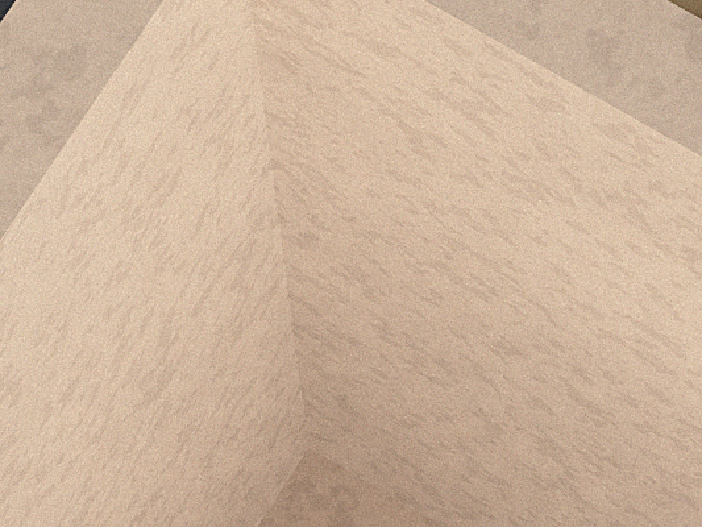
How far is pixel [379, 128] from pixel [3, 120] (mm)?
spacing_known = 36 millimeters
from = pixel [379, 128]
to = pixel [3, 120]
36mm
